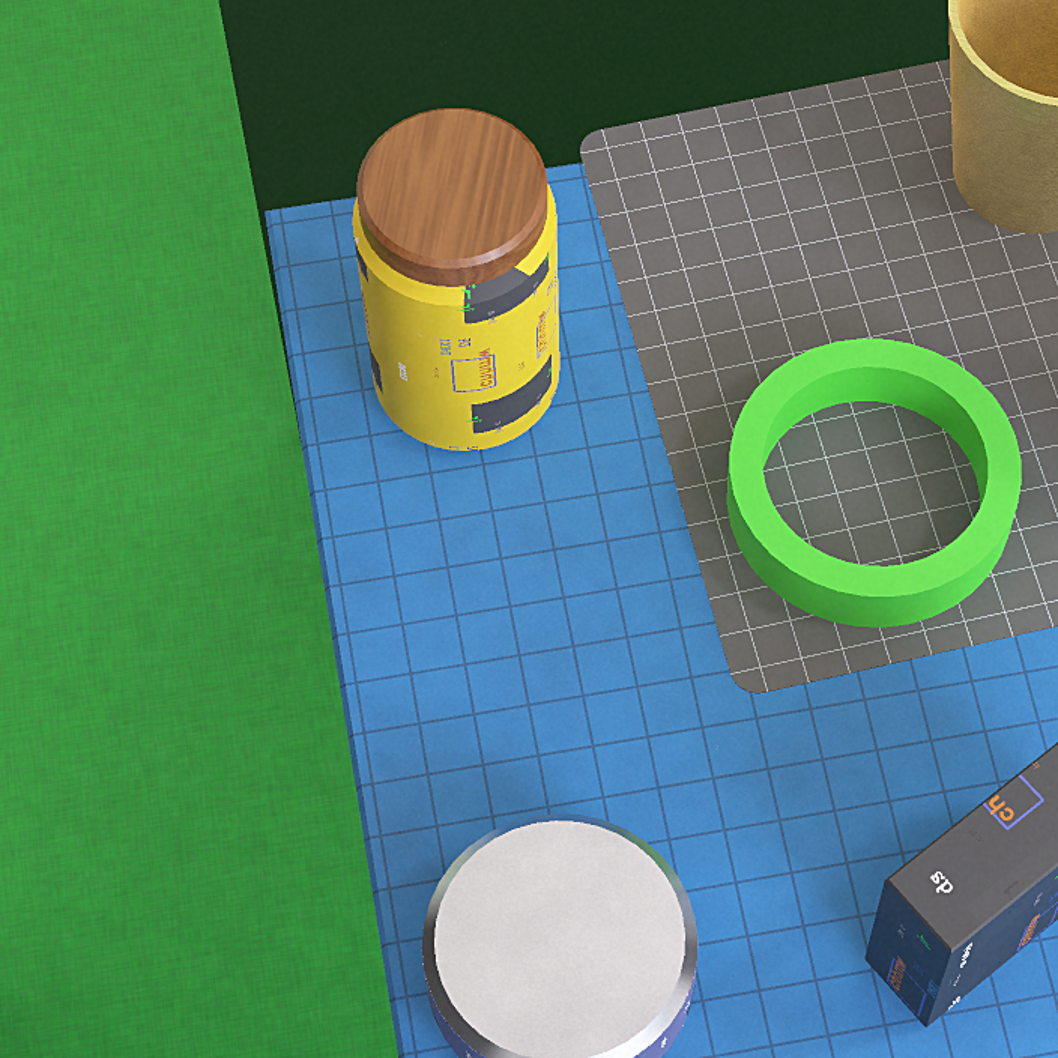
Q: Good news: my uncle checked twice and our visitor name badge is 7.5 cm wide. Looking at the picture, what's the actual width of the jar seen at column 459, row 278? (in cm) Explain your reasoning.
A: Distance ≈ 94.1 cm
Edges: (360, 281), (556, 277)
Apparent size = √((556 - 360)² + (281 - 277)²) = 196 px
Focal length ≈ 2950 px
Physical size = distance × apparent size / focal length = 94.1 × 196 / 2950 = 6.3 cm
